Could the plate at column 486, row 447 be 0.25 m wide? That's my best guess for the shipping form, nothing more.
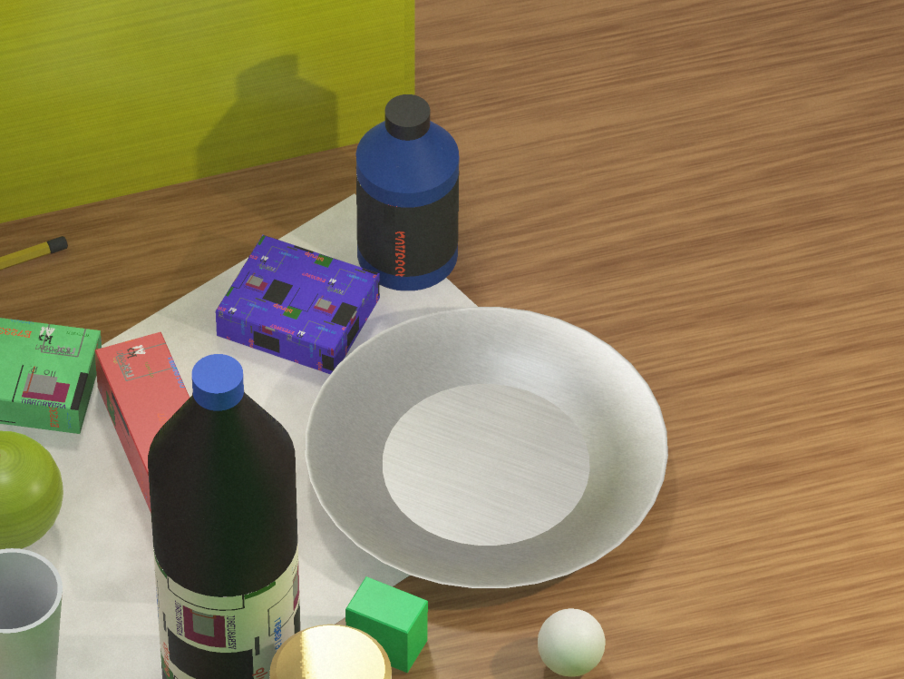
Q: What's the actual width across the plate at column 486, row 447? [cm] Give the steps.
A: Depth ≈ 296.8 cm
Opposite edges: (306, 447), (666, 447)
Apparent span = 666 - 306 = 360 px
Focal length ≈ 4530 px
Physical span = depth · apparent span / focal length = 296.8 · 360 / 4530 = 23.6 cm
